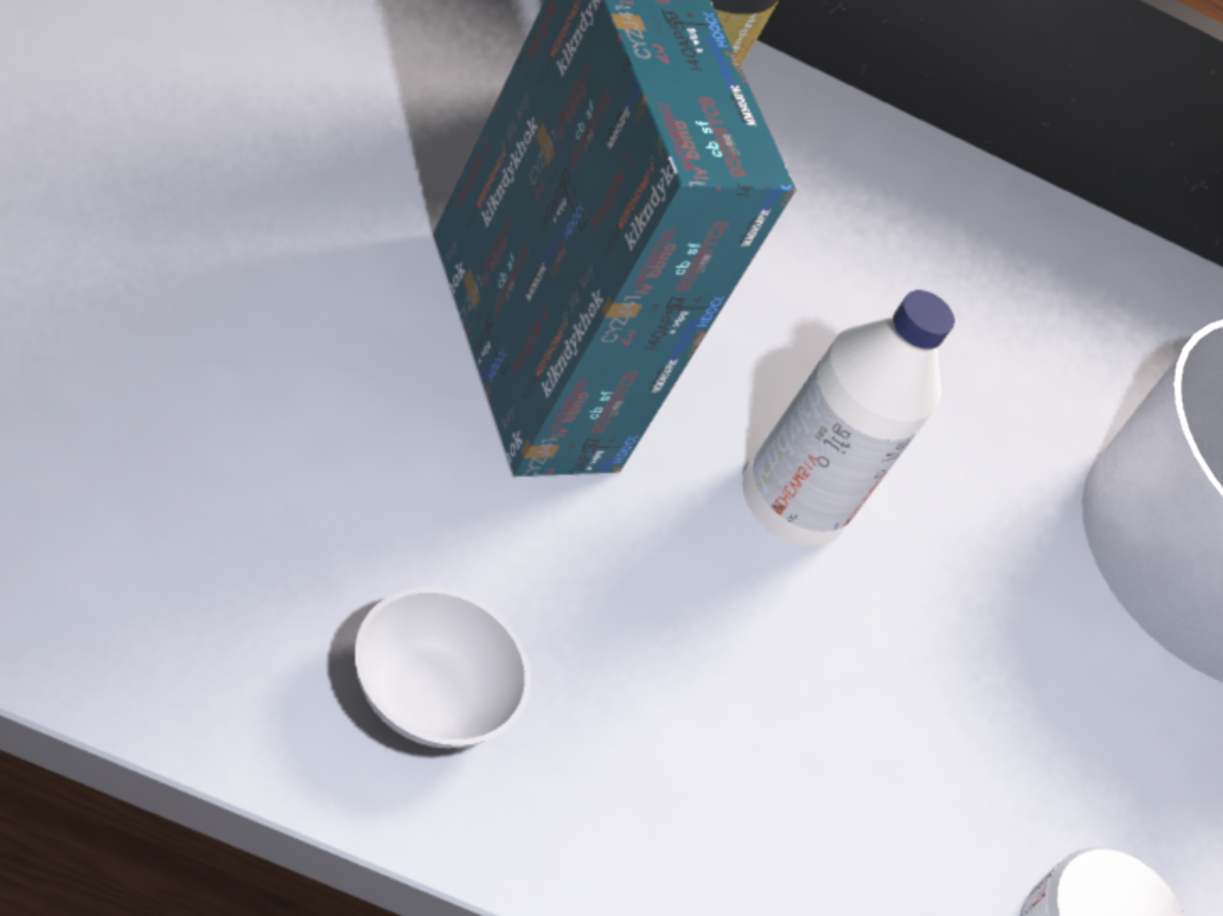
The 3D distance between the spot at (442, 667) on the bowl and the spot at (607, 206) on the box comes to 0.241 m.
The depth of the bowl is 1.133 m.
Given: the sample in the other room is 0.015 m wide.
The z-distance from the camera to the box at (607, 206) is 1.147 m.
